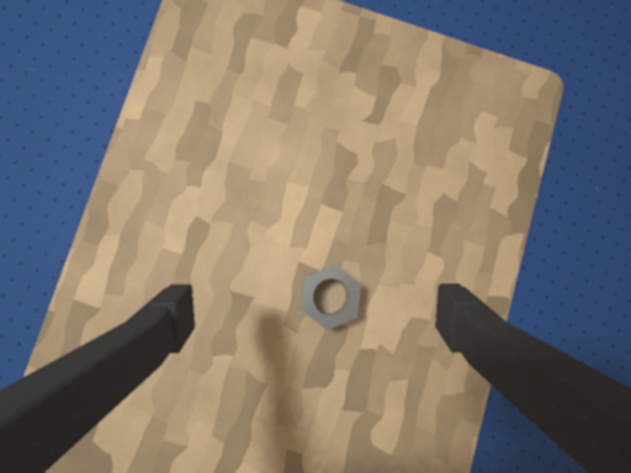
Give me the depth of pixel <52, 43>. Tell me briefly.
About 24.8 cm from the camera.

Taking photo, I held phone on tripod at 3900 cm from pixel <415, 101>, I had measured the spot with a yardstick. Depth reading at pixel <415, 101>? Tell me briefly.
I think there's been a mix-up: it looks like 26 cm, not 3900 cm.

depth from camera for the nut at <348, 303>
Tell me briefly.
About 23 cm from the camera.

